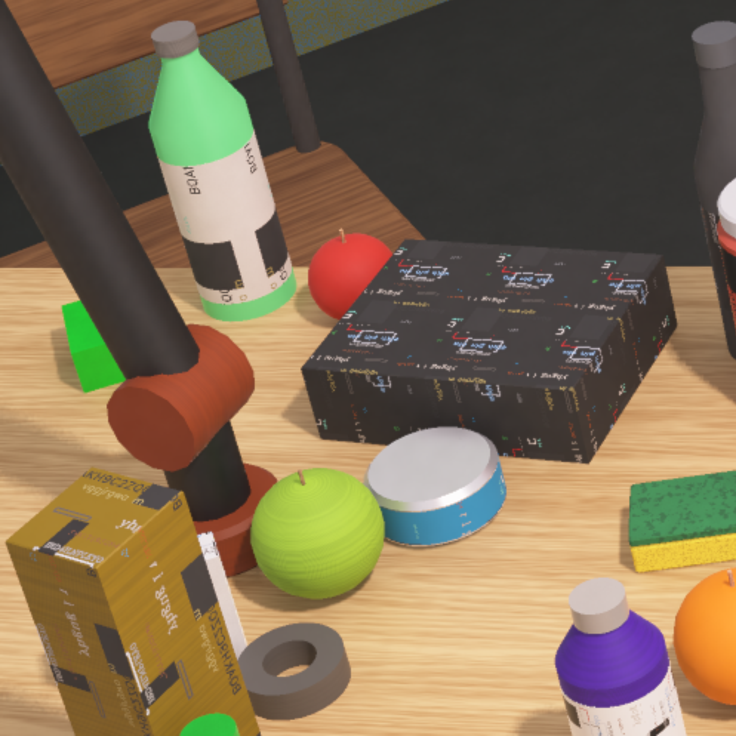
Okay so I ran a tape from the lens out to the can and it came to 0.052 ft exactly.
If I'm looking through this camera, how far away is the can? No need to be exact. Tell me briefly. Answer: That 0.052 ft doesn't fit this picture. I'd estimate 6 ft.
